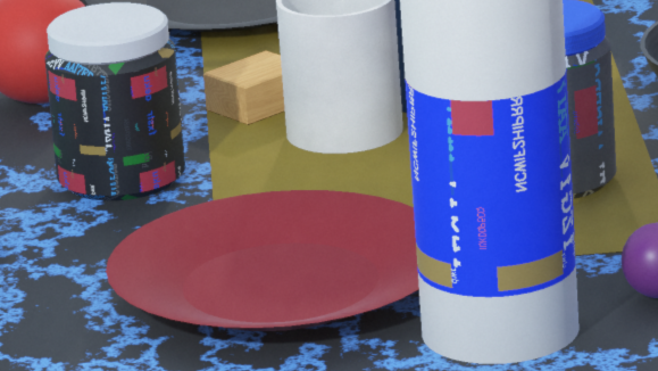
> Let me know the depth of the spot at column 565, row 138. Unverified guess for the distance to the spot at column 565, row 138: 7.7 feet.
6.9 feet
